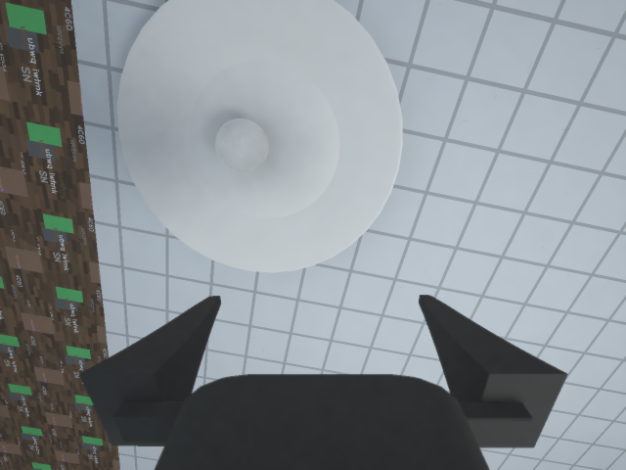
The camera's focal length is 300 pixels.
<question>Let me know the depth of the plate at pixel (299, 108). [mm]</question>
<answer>about 256 mm</answer>
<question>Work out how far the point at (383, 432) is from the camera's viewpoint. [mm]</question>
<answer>about 65 mm</answer>
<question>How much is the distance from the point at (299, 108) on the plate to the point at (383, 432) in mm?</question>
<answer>about 245 mm</answer>
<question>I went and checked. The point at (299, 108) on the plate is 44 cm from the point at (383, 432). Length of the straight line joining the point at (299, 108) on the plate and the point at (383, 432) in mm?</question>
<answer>440 mm</answer>
